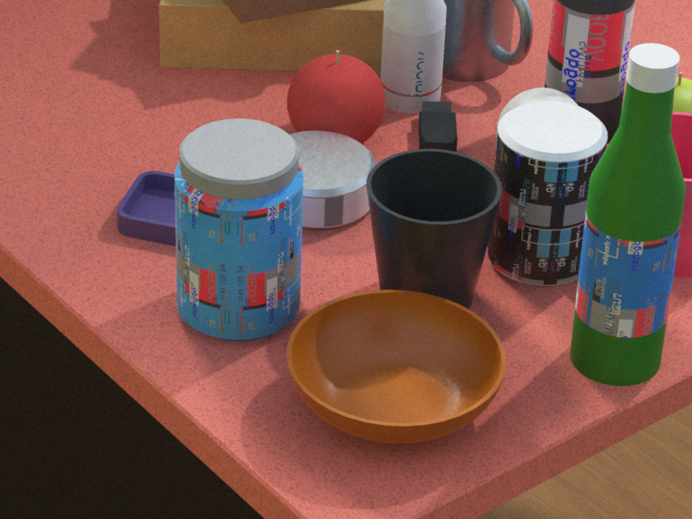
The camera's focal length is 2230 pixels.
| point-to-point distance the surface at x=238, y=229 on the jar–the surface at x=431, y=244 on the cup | 13 centimeters |
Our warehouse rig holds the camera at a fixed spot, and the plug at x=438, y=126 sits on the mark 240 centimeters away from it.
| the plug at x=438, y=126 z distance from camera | 240 centimeters |
